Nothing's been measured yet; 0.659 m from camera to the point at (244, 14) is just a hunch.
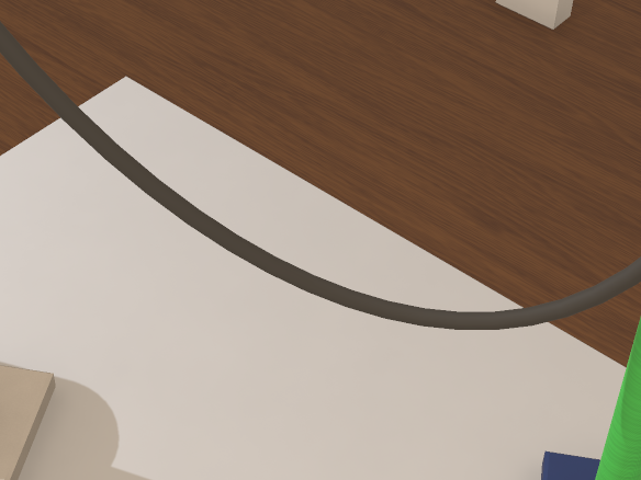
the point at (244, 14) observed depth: 2.206 m
